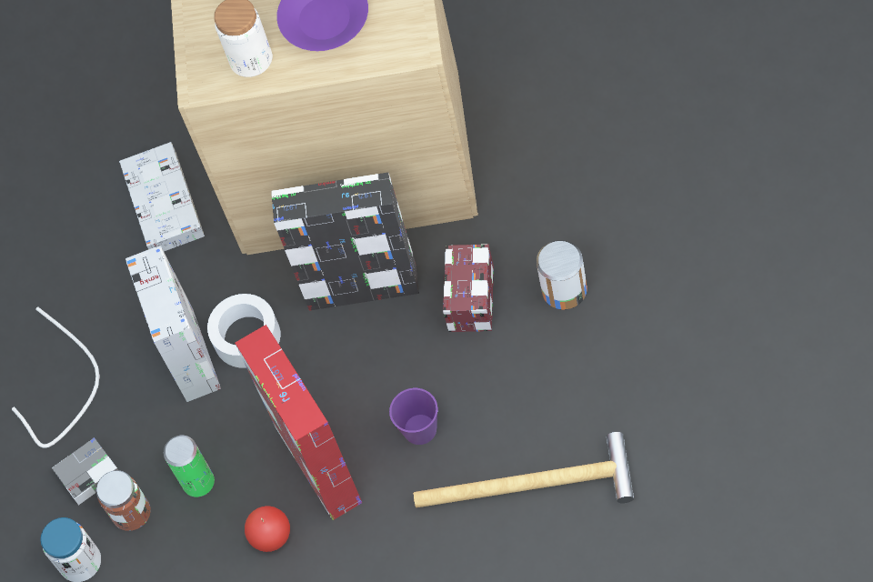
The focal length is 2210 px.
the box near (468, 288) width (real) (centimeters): 8
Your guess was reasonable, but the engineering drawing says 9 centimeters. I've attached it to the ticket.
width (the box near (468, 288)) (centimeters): 9
